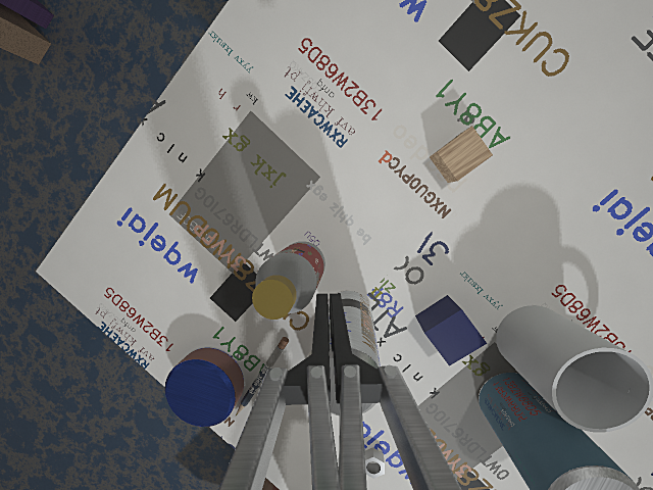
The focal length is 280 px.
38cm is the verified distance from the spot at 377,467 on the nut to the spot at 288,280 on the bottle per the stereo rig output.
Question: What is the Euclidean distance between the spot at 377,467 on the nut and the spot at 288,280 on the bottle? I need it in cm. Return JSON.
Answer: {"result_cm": 38}

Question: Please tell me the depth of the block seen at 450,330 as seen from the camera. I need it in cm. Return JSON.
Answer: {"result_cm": 35}

